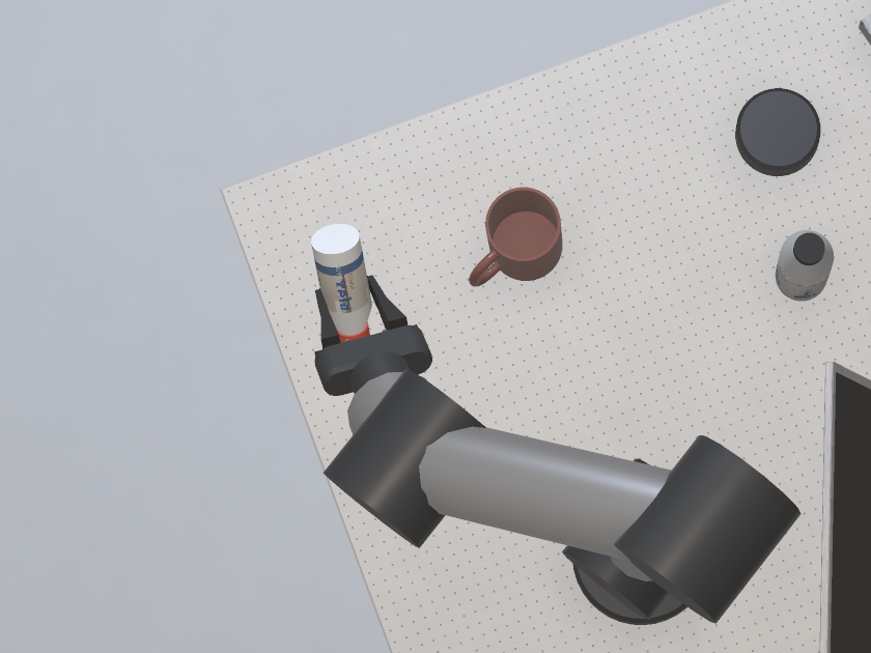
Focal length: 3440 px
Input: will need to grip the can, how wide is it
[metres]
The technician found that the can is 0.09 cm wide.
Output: Roughly 0.09 m. The 0.09 cm figure must have the wrong number or unit.
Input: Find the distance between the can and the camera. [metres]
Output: roughly 3.45 m
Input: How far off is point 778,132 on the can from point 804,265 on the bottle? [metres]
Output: roughly 0.18 m
